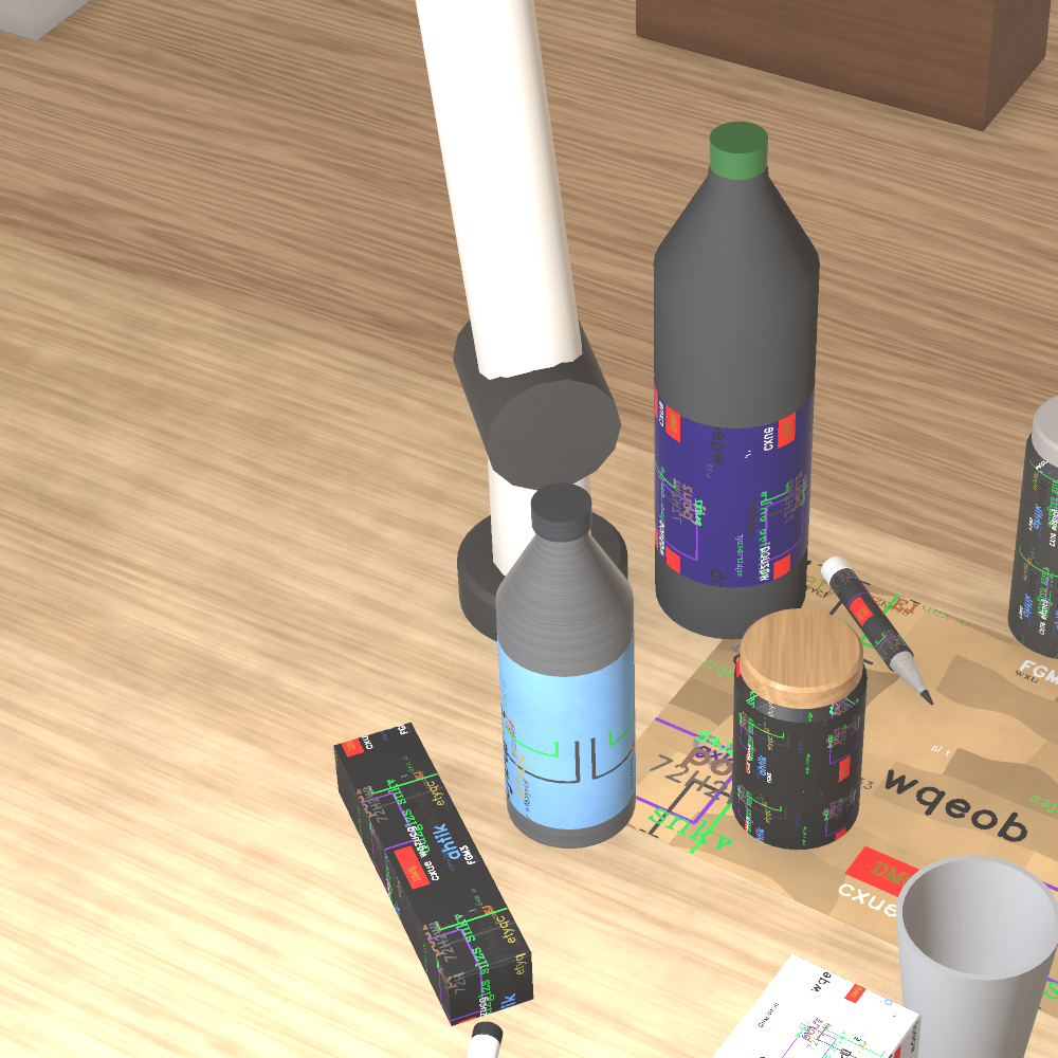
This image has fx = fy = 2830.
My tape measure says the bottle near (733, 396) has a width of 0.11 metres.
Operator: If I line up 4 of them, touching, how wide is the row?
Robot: 0.44 metres
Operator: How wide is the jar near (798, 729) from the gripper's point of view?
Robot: 0.09 metres
